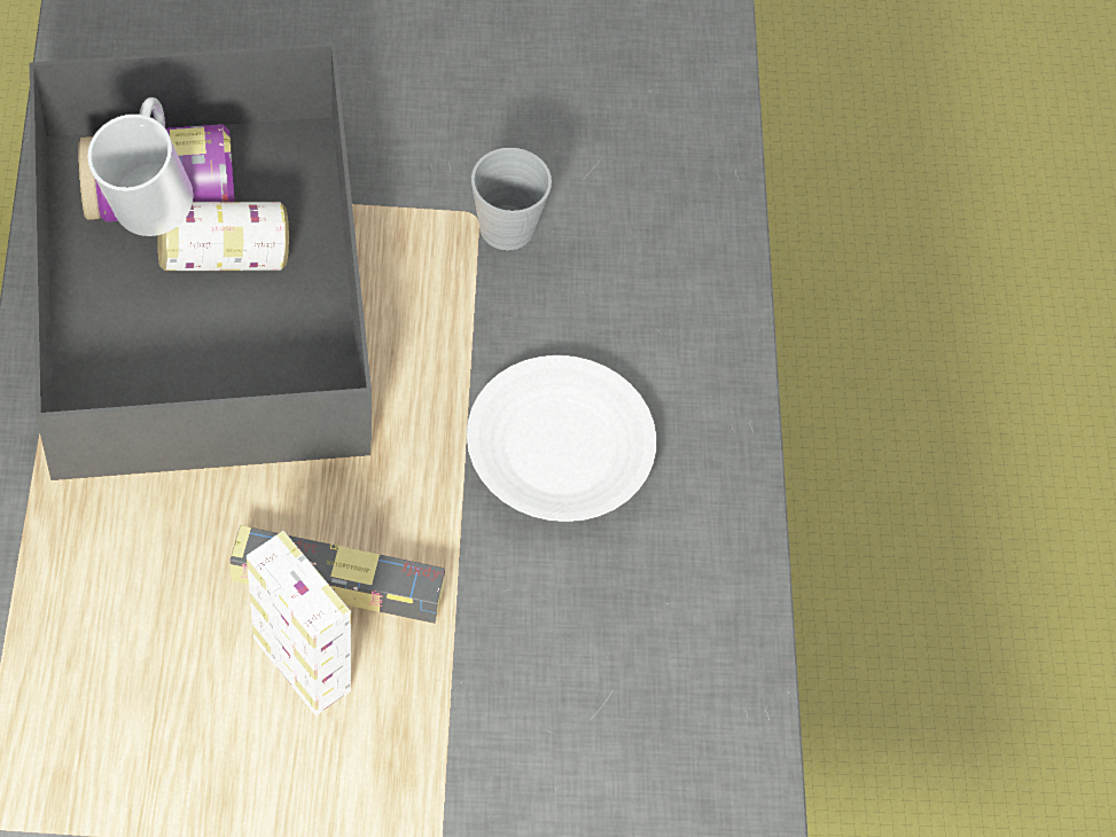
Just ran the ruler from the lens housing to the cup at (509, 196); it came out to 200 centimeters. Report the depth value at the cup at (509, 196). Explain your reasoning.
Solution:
Depth = 200.0 cm (given)
No estimate is needed, so the answer is 200.0 cm.
